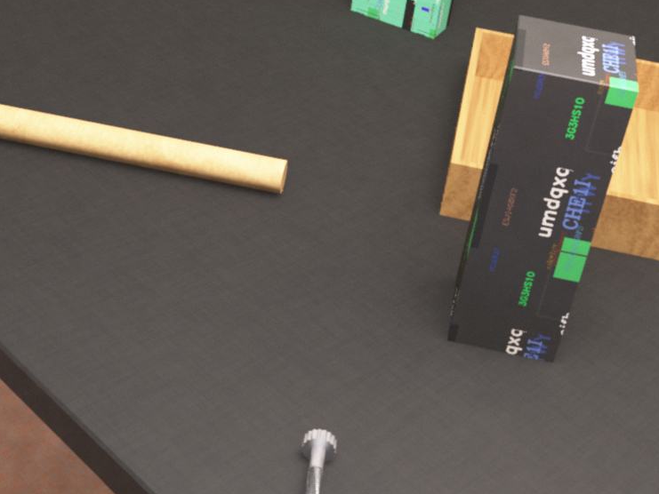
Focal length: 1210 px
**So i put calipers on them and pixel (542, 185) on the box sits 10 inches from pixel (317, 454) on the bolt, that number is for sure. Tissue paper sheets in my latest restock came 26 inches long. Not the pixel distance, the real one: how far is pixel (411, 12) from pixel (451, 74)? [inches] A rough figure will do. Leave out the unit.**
4

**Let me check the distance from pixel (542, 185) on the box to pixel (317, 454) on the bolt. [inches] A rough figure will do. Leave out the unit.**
10

